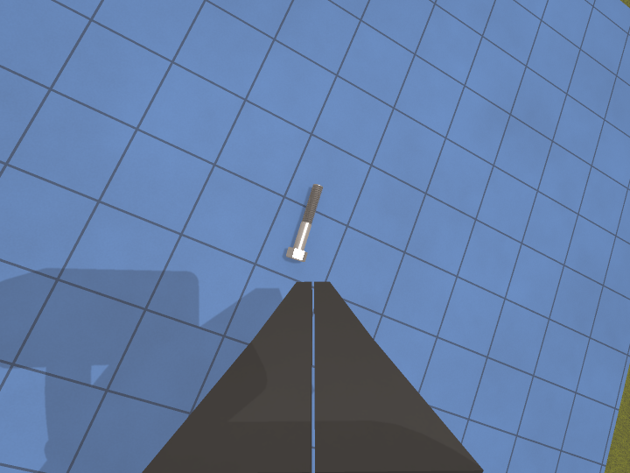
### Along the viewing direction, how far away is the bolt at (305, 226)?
0.15 m

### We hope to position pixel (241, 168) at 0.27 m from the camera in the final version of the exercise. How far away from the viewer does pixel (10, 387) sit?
0.12 m

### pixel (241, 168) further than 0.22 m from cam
no

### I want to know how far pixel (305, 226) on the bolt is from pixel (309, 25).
0.12 m

